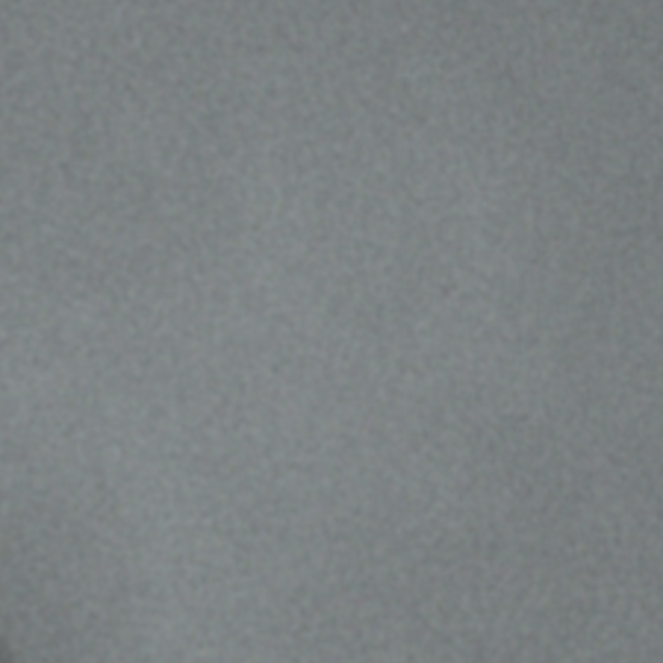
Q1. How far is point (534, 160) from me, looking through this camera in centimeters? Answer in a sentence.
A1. Along the camera's viewing axis, point (534, 160) is 16.3 centimeters out.

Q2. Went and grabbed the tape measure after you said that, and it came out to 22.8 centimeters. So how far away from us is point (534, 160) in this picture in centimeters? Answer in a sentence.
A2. In camera coordinates, point (534, 160) has a depth of 22.8 centimeters.

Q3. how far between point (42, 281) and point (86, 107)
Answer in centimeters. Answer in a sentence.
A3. The direct distance between point (42, 281) and point (86, 107) works out to 2.2 centimeters.

